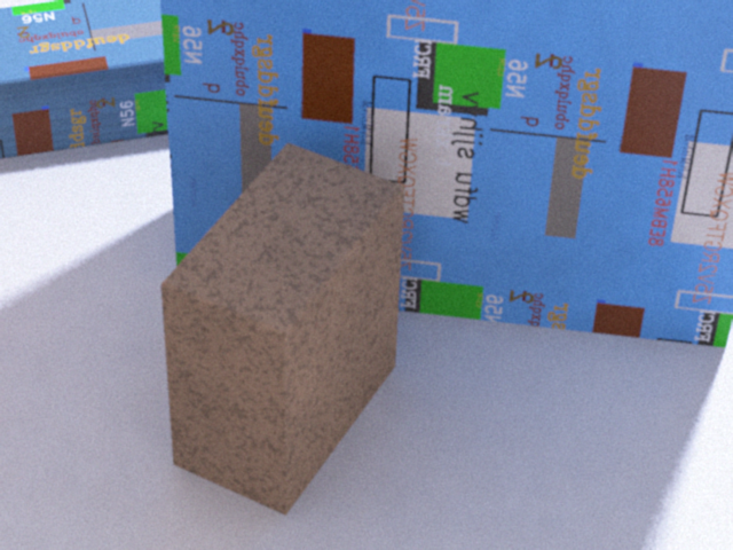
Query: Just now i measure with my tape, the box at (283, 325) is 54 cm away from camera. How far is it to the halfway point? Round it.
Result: 27 cm
